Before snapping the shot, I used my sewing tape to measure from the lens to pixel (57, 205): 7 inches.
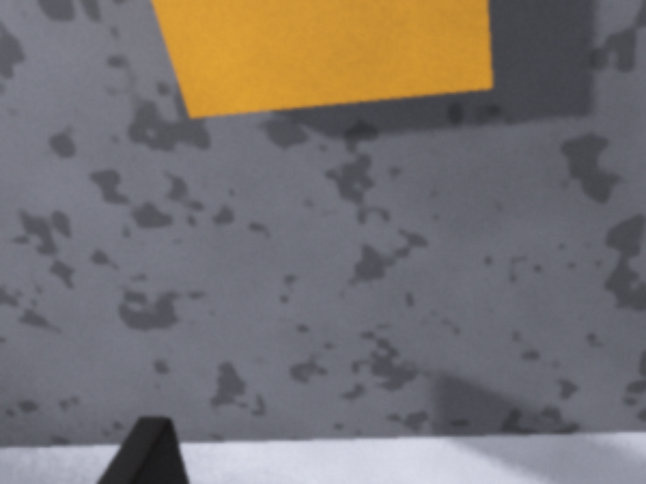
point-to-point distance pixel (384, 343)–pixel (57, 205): 4 inches
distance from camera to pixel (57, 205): 7 inches
